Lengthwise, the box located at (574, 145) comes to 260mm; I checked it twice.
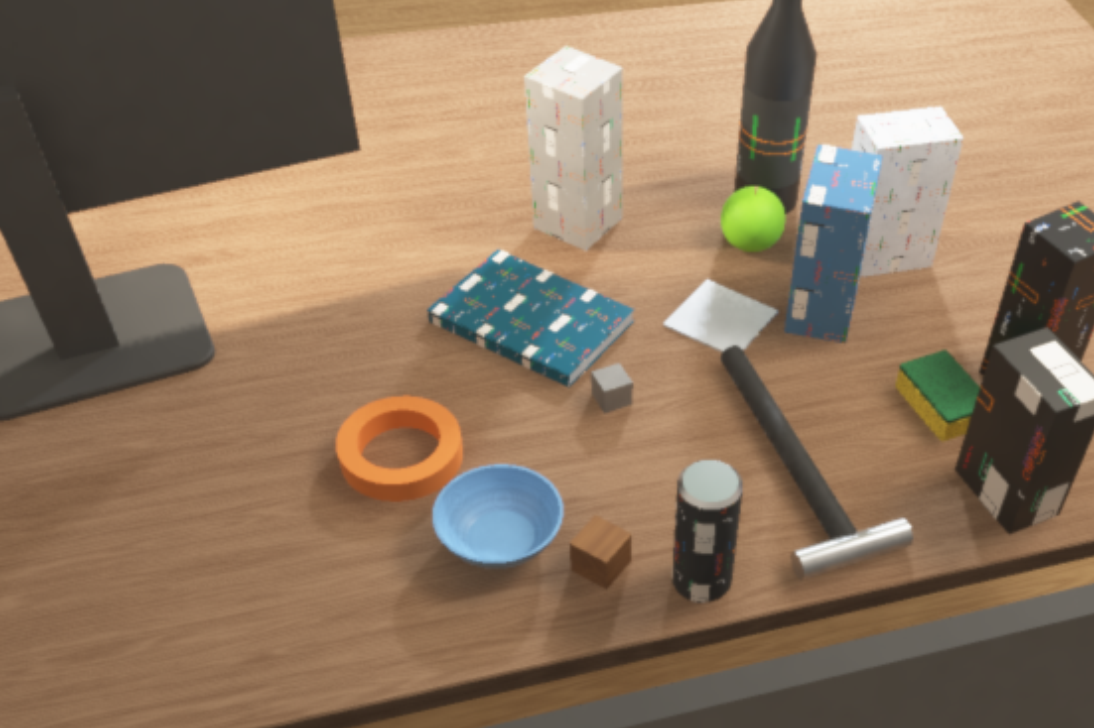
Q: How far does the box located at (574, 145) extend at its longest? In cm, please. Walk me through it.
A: True size ~ 26.0 cm (your figure)
So the length is 26.0 cm.
